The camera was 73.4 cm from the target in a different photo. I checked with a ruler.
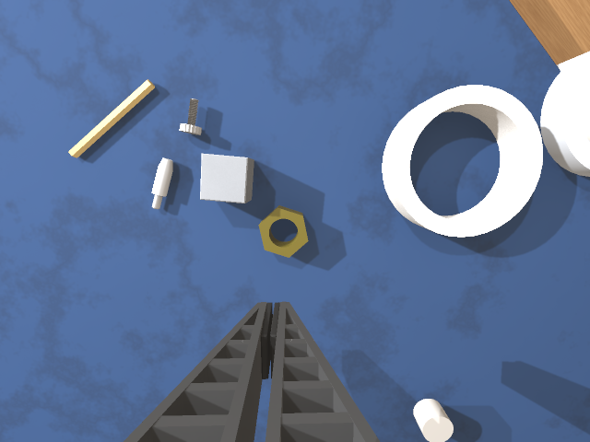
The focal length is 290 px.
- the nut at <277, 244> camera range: 21.1 cm
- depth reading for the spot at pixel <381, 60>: 20.3 cm
